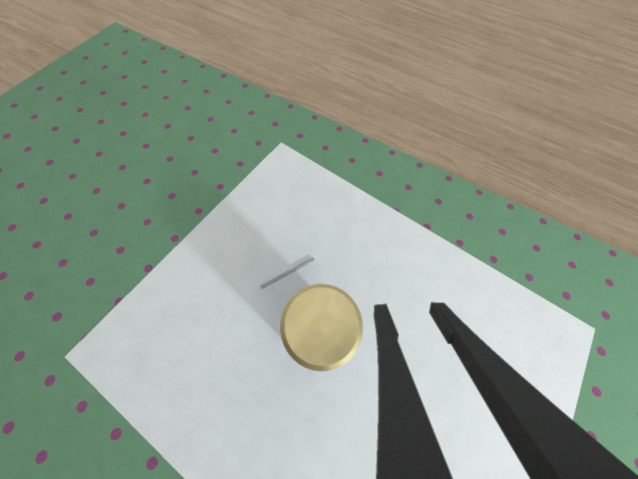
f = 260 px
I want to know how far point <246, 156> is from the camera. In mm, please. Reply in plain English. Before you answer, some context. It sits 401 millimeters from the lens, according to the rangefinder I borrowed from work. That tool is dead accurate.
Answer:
The depth is 401 millimeters.
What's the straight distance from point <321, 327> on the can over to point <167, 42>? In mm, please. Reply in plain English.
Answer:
Straight line: 2312 millimeters.
